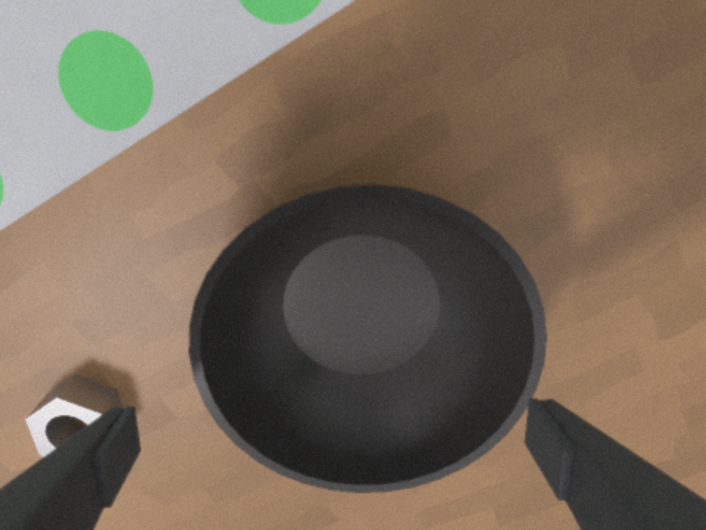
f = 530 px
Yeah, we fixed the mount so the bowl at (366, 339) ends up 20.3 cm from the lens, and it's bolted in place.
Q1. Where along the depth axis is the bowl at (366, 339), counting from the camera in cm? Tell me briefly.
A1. From what you told me, 20.3 cm.

